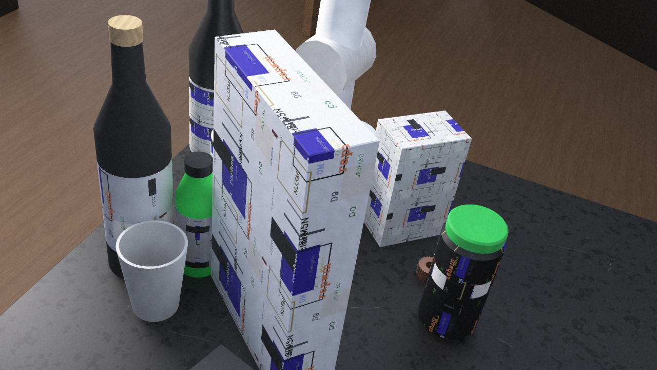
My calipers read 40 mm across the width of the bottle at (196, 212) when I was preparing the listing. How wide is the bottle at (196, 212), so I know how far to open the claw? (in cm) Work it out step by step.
Real span ≈ 4.0 cm (as stated)
No estimate is needed, so the answer is 4.0 cm.
